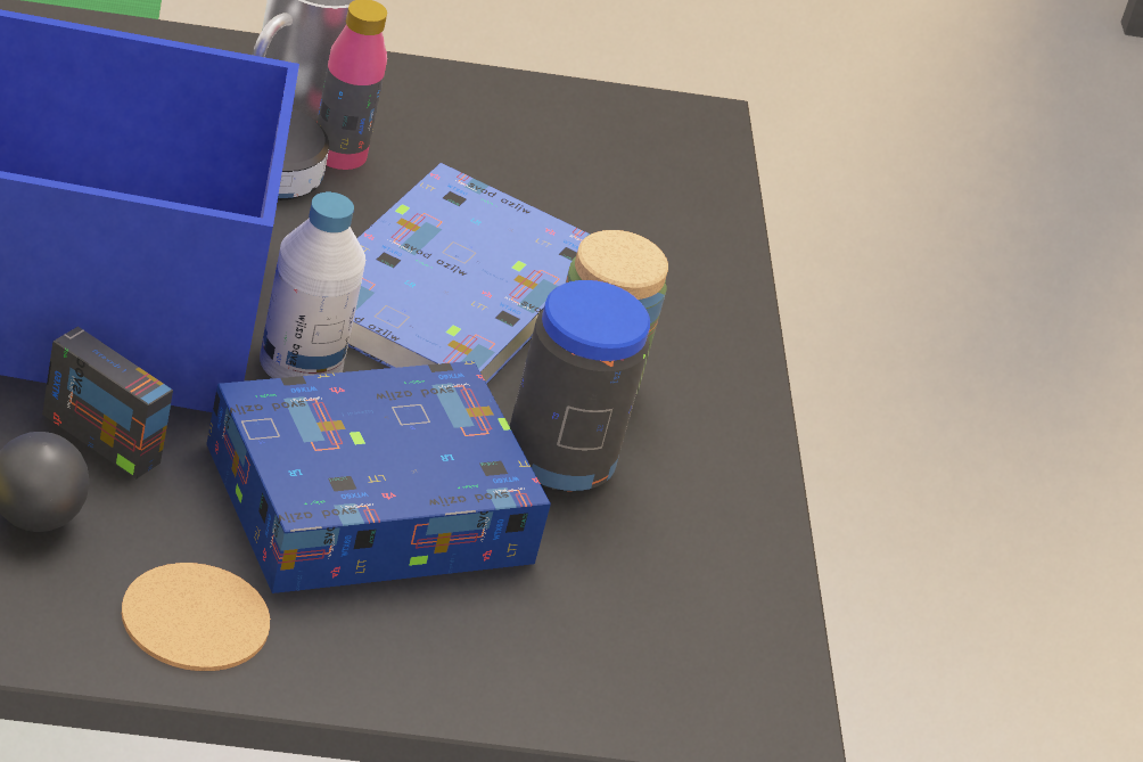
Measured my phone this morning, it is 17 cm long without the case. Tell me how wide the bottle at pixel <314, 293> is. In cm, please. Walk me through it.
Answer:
Depth ≈ 249.8 cm
Edge pixels: (275, 279), (357, 295)
Size in the image = √((357 - 275)² + (295 - 279)²) = 84 px
Focal length ≈ 3550 px
True size = depth × size in the image / focal length = 249.8 × 84 / 3550 = 5.9 cm
